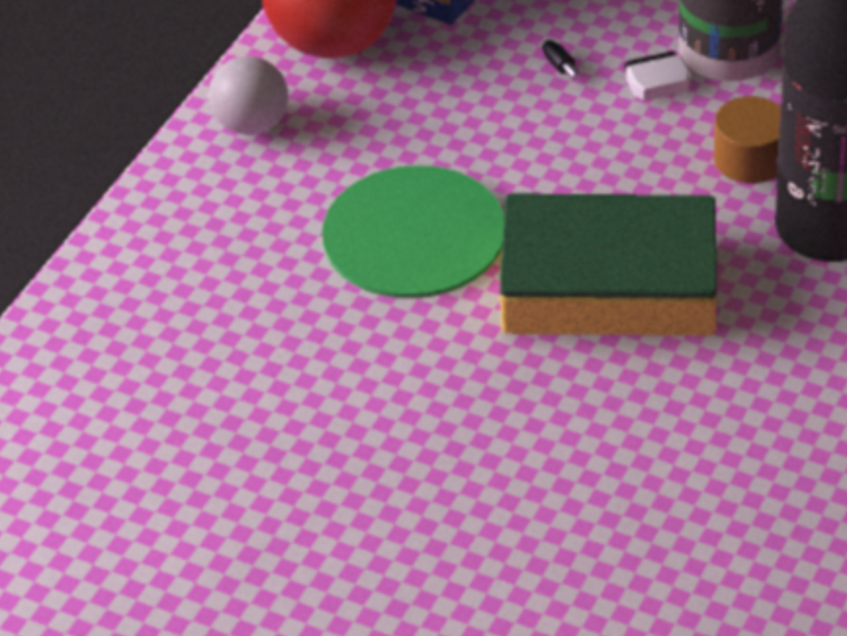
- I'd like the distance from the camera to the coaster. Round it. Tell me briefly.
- Estimated at 144 cm.
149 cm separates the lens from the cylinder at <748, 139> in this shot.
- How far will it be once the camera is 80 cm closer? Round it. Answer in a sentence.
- Going by the figure you gave, it's 69 cm.
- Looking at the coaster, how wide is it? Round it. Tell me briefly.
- 9 cm
